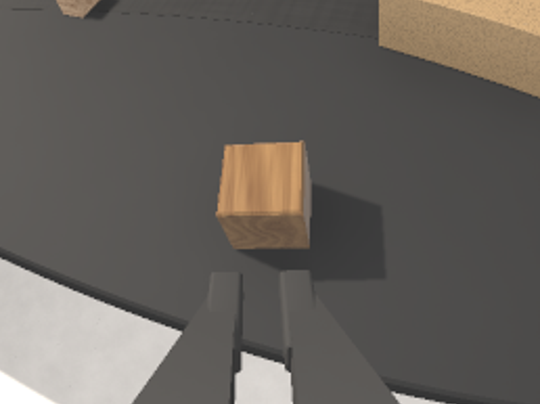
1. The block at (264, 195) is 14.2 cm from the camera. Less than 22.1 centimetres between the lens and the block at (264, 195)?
yes
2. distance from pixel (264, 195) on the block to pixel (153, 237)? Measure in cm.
5.1 centimetres
